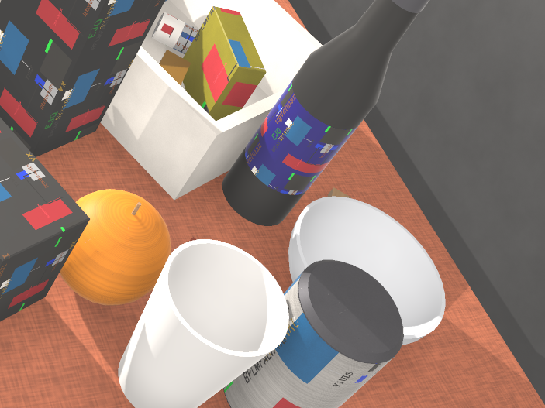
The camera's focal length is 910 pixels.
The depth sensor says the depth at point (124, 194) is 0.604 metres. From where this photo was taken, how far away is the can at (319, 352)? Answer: 0.557 metres
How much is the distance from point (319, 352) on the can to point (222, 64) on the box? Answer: 0.31 metres
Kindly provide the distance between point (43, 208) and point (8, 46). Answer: 0.168 metres
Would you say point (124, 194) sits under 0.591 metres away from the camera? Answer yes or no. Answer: no
